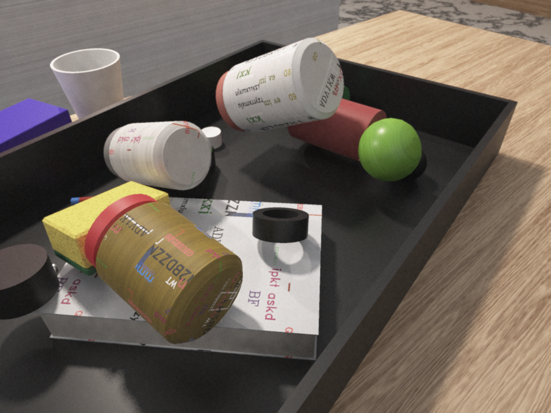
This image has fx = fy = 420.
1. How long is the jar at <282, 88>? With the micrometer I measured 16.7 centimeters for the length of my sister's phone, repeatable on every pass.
Looks like 15.1 centimeters.
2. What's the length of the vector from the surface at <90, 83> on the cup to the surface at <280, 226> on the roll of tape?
It comes to 38.3 centimeters.
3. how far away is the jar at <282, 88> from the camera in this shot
42.8 centimeters or so.
